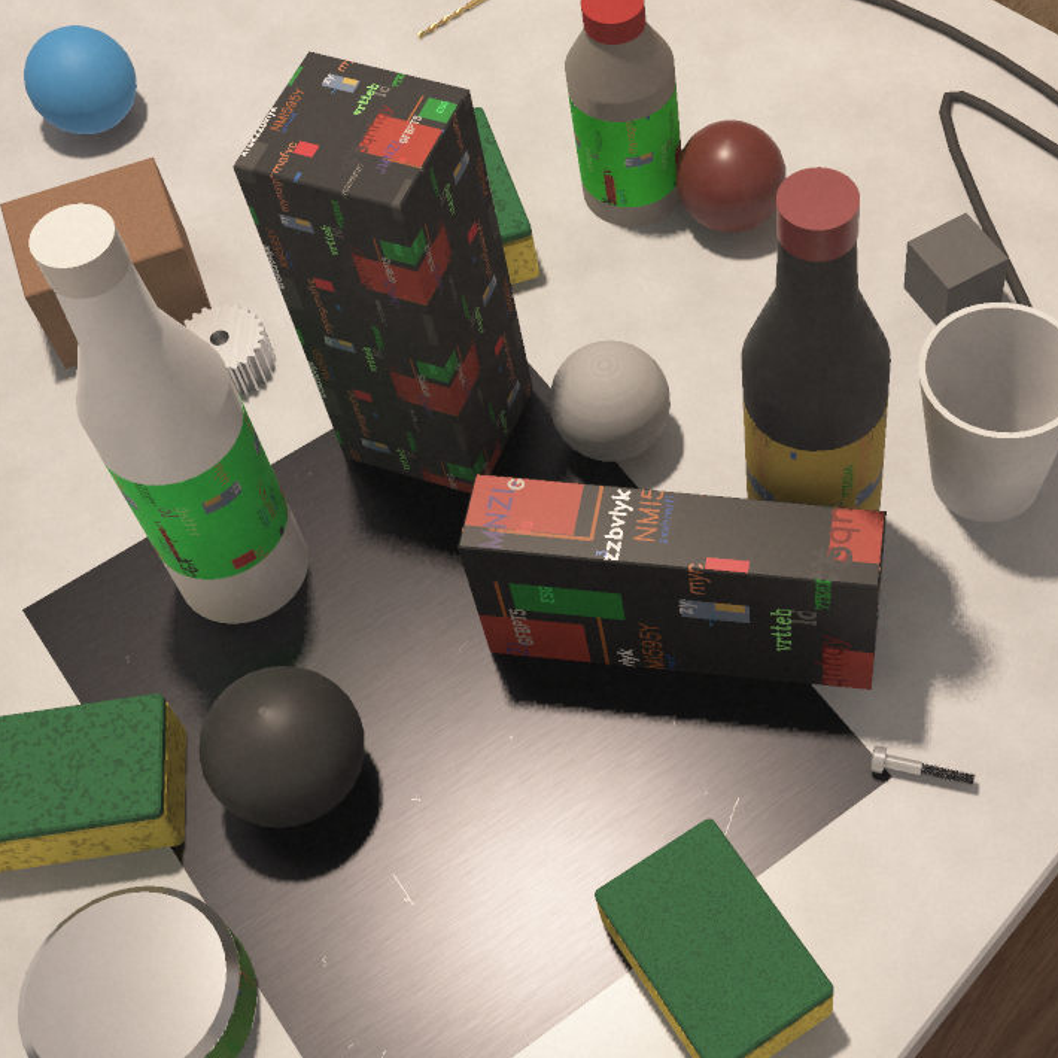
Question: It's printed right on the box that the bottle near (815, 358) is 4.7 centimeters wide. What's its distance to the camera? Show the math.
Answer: Physical size = 4.7 cm (your figure)
Edge pixels: (749, 332), (888, 341)
Apparent size = √((888 - 749)² + (341 - 332)²) = 139 px
Focal length ≈ 1780 px
Depth = focal length · physical size / apparent size = 1780 · 4.7 / 139 = 60.2 cm
